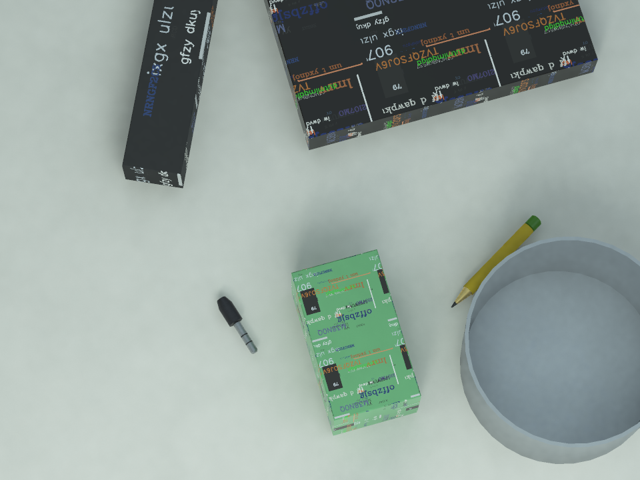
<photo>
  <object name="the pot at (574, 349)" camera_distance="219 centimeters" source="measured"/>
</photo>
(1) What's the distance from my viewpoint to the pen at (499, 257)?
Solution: 220 centimeters
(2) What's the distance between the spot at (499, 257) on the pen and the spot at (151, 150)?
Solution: 35 centimeters
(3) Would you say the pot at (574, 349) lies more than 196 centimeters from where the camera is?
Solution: yes
